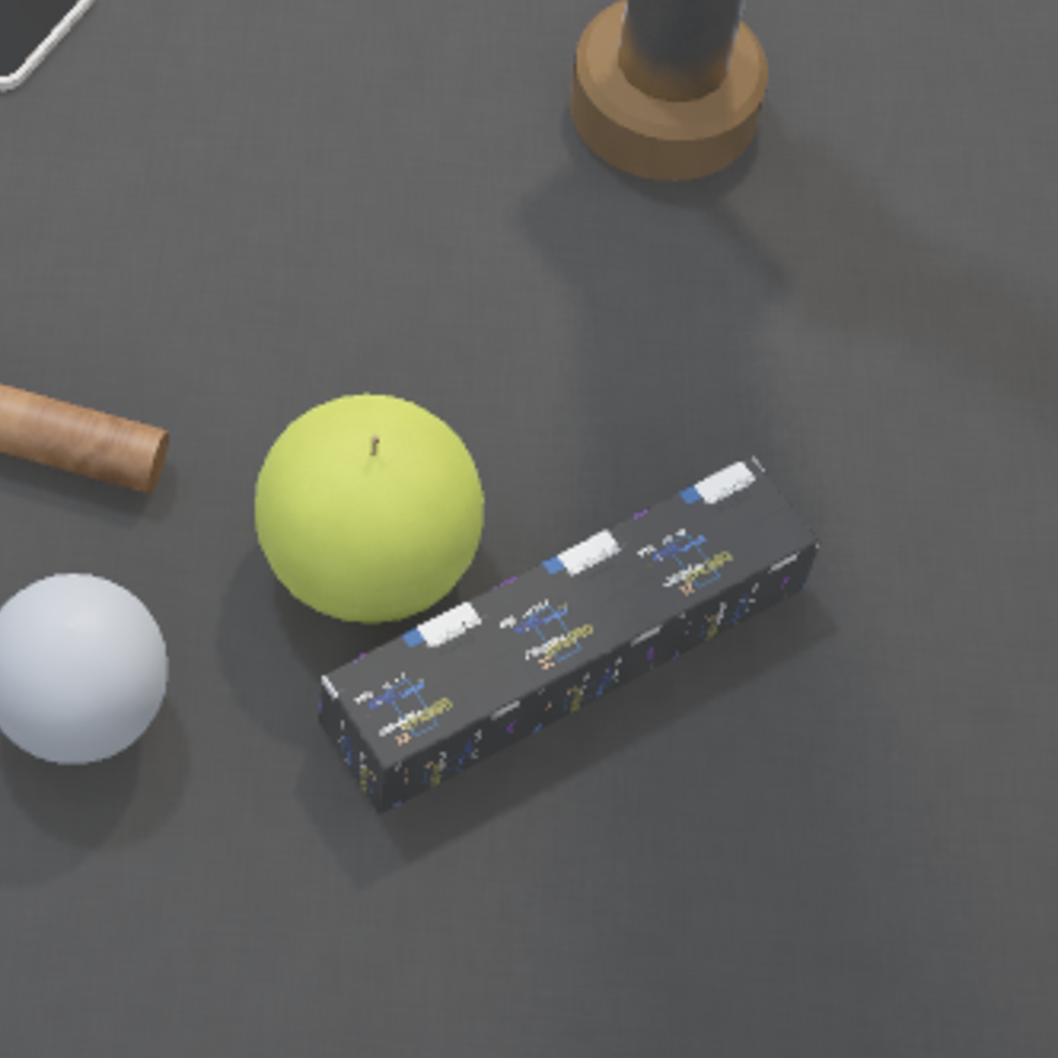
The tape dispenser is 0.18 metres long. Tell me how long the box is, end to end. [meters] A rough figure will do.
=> 0.19 metres
